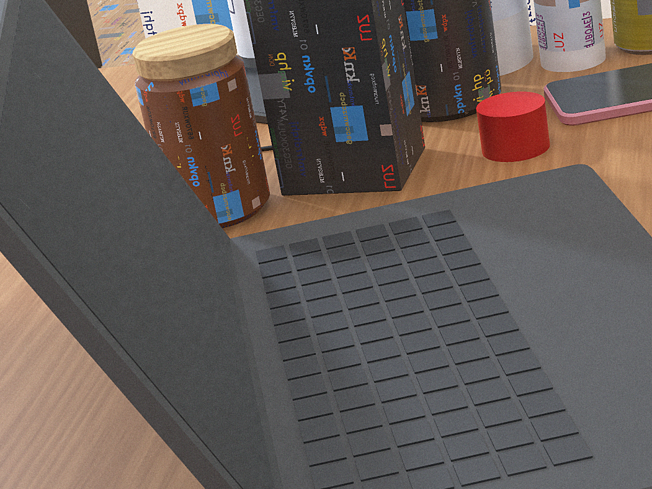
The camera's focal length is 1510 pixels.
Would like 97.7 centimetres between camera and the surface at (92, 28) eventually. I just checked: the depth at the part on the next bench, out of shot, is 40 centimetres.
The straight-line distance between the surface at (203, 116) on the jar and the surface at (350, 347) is 21 centimetres.
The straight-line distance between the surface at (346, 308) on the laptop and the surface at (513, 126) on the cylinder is 21.2 centimetres.
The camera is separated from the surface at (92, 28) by 377.6 centimetres.
